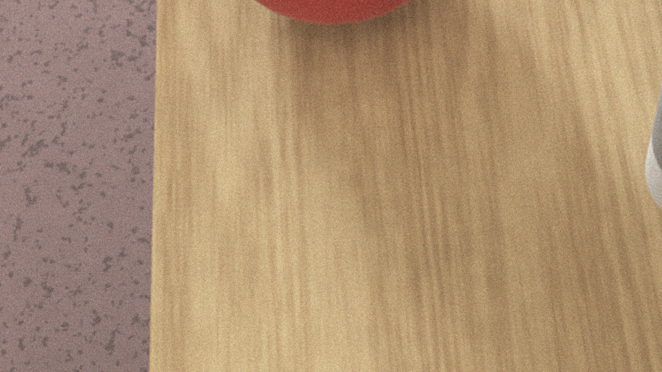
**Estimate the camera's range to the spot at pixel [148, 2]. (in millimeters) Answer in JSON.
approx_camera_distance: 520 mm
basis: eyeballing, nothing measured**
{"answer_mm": 1727}

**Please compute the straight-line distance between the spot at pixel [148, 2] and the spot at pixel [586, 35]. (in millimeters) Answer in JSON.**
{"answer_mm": 1341}

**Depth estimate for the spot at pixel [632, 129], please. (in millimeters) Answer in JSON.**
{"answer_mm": 410}

